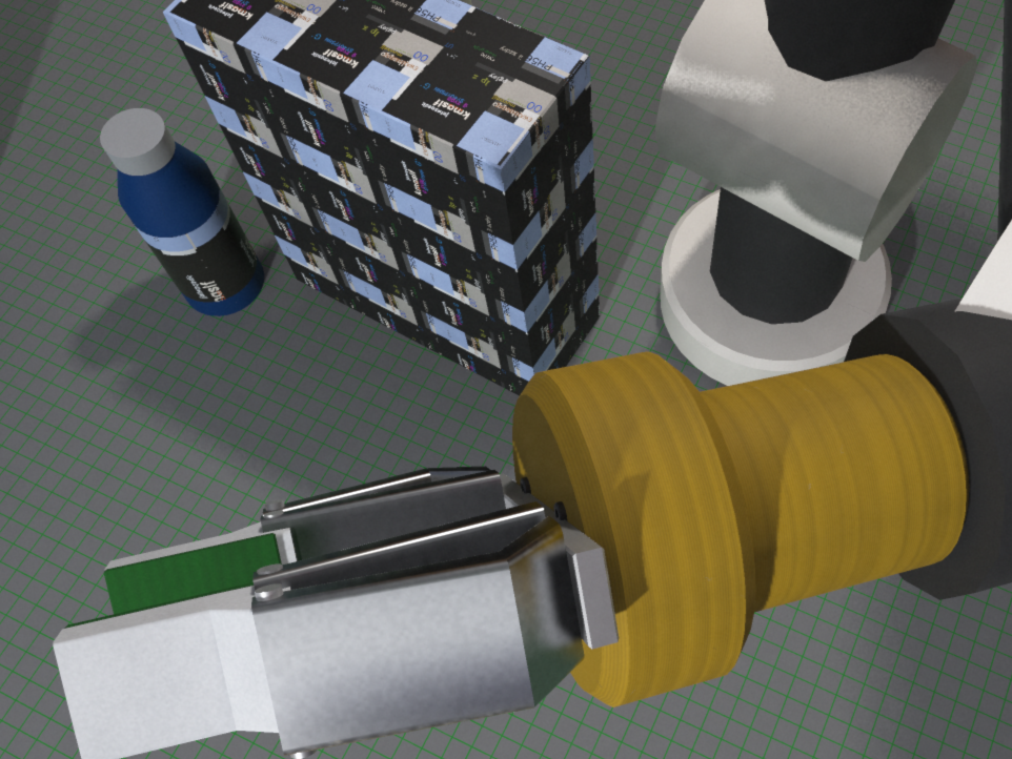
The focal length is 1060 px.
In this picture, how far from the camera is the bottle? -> 52.3 cm
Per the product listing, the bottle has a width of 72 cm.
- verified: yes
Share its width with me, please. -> That 72 cm doesn't fit this picture. I'd estimate 4.6 cm.
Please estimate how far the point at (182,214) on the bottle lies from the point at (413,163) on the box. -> 16.4 cm
